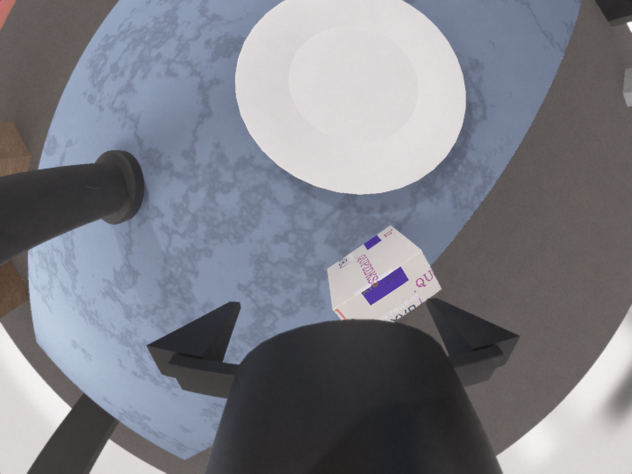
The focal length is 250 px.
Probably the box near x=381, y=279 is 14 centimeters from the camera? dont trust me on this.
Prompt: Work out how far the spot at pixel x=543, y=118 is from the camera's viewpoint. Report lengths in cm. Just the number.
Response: 75.7

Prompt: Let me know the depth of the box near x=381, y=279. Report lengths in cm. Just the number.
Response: 17.7

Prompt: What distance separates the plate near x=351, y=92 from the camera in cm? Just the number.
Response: 20.8

